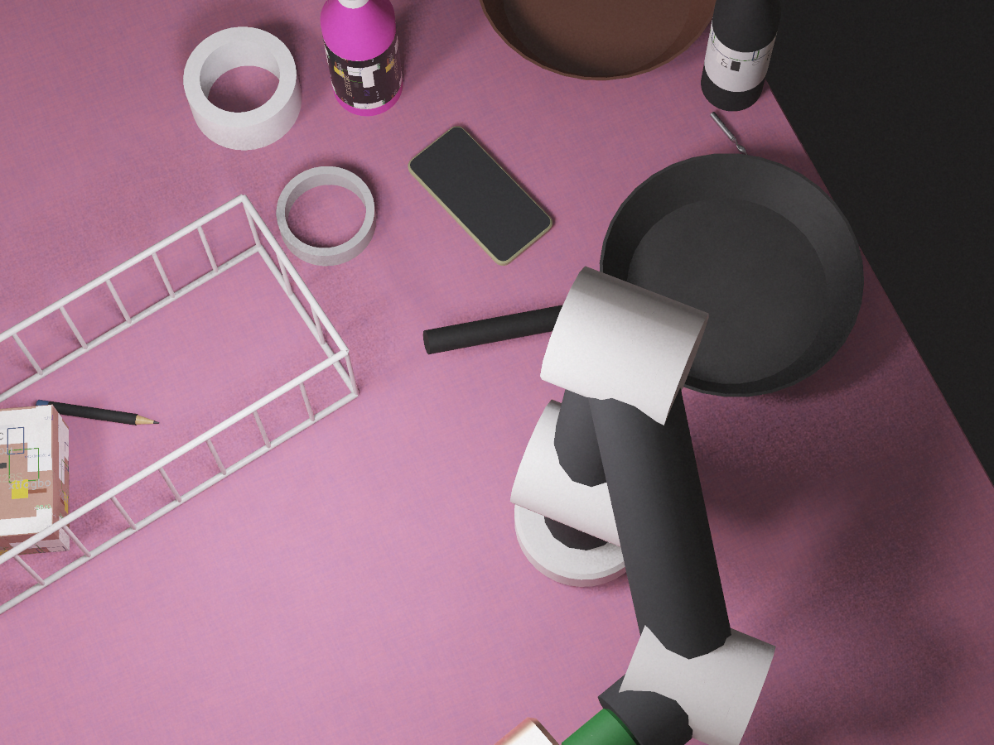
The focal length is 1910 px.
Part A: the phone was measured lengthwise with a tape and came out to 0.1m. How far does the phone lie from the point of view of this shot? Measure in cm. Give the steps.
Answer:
True span = 10.0 cm (as stated)
Edge pixels: (431, 143), (529, 246)
Span in the image = √((529 - 431)² + (246 - 143)²) = 142 px
Distance from the camera = focal length × true span / span in the image = 1910 × 10.0 / 142 = 134.5 cm
